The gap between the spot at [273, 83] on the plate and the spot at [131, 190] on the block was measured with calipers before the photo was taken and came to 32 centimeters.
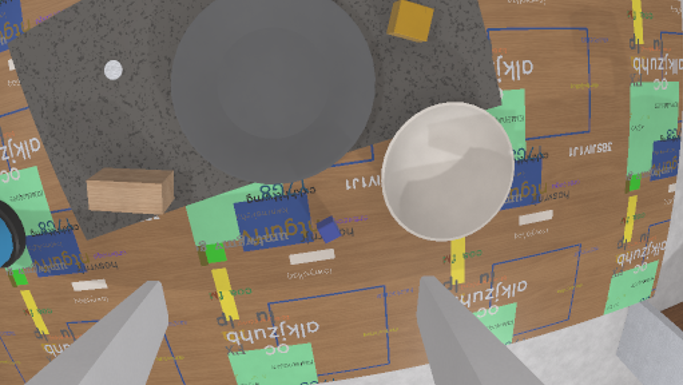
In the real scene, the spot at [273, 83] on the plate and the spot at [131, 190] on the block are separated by 32 centimeters, point to point.
